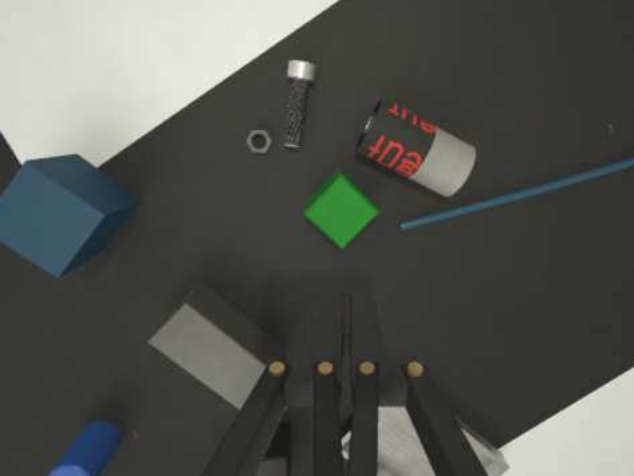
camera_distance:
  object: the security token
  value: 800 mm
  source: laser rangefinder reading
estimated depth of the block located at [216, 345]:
243 mm.
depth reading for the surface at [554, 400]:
293 mm.
